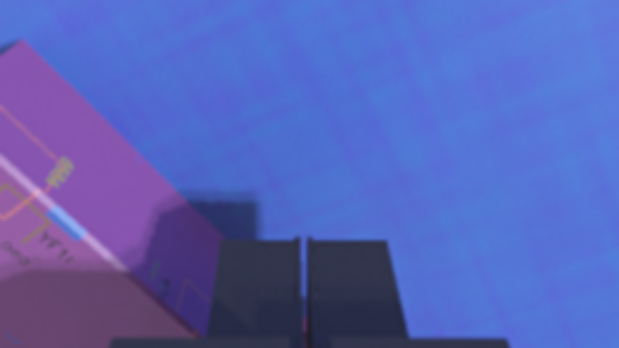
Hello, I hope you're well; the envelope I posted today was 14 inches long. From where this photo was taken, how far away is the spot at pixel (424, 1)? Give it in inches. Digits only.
4.3

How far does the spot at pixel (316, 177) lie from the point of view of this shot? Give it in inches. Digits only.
5.1

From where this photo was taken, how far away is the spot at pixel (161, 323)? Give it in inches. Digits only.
4.3

